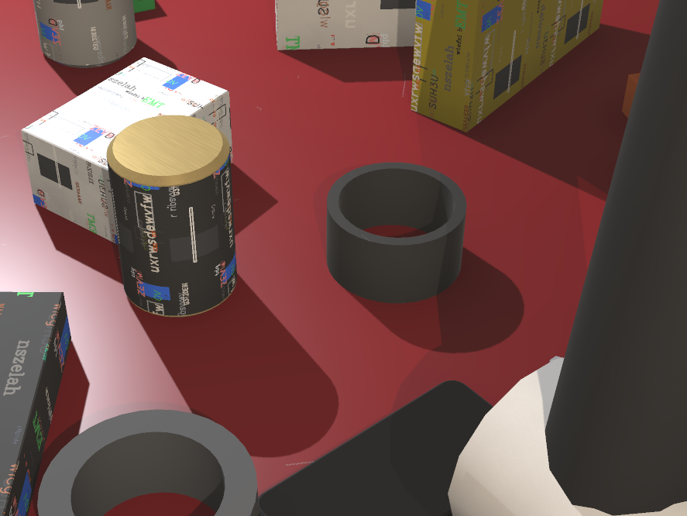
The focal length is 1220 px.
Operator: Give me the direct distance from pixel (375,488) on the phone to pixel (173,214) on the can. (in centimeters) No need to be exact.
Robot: 20 centimeters
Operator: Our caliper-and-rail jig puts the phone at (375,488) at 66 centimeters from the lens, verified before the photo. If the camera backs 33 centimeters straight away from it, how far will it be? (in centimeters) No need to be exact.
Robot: 99 centimeters
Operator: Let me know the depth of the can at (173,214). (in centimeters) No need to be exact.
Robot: 72 centimeters
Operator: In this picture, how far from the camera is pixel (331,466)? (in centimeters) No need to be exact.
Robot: 67 centimeters
